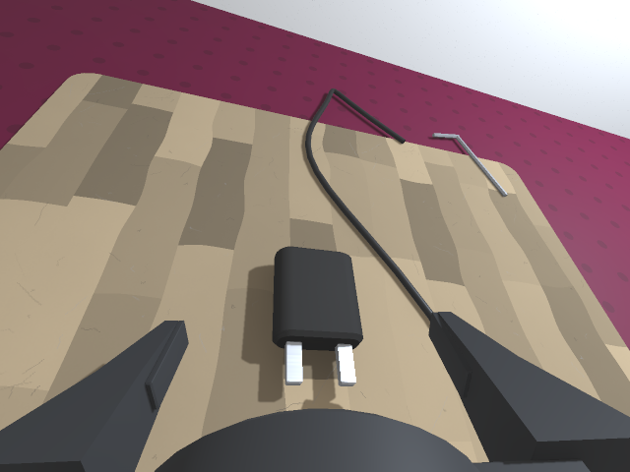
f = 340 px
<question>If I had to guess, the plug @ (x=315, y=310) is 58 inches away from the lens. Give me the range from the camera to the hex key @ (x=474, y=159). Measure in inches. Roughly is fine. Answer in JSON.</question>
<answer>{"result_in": 12}</answer>
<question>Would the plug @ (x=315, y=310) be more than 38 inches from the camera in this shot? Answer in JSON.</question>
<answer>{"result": false}</answer>
